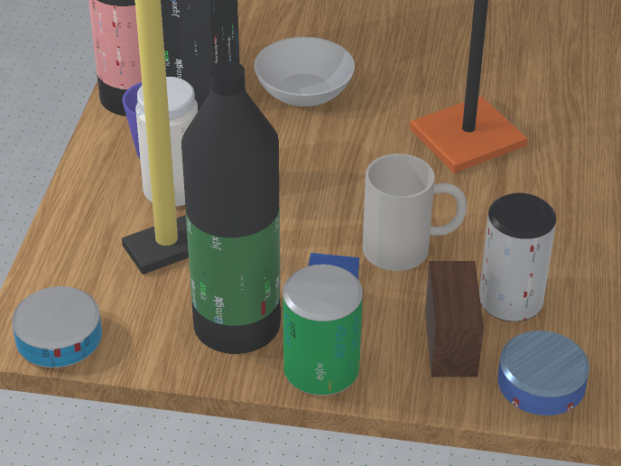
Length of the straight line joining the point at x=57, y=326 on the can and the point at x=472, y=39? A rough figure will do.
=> 2 feet
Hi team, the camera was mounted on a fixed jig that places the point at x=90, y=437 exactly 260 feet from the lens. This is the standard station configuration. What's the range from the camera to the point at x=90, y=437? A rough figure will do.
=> 260 feet can't be right. It looks like about 8 feet.
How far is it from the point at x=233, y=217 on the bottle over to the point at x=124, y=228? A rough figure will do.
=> 1 foot
